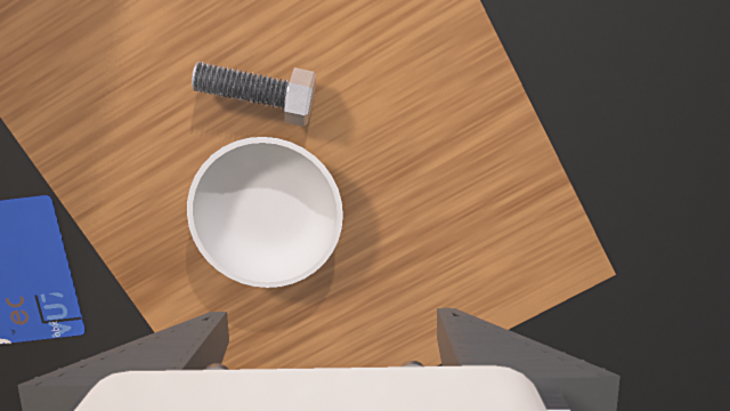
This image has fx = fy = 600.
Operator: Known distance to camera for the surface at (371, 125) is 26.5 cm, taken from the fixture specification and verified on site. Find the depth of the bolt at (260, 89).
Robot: 24.6 cm
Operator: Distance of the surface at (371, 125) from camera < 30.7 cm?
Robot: yep
